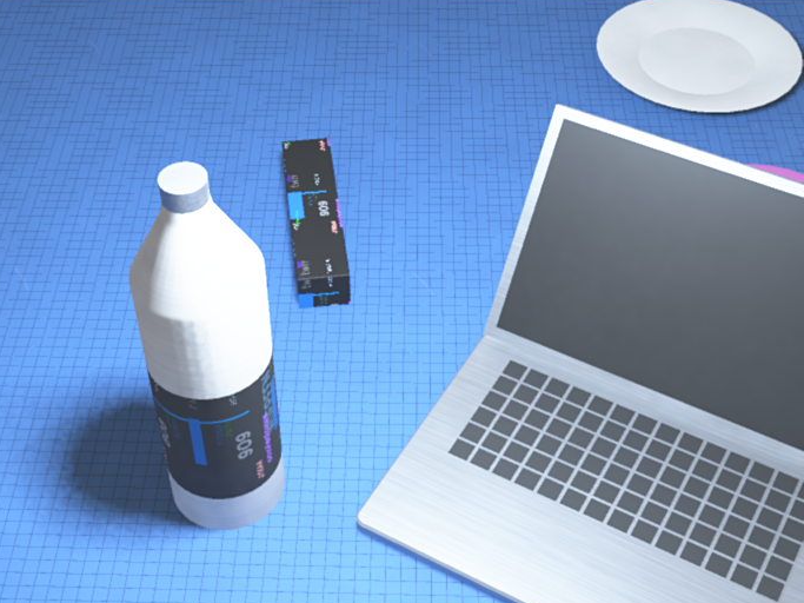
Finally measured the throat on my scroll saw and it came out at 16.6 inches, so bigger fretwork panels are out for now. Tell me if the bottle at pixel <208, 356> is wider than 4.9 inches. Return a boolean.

False

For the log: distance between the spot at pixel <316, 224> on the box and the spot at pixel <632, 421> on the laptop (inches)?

13.1

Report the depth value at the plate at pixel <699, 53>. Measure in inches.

53.8

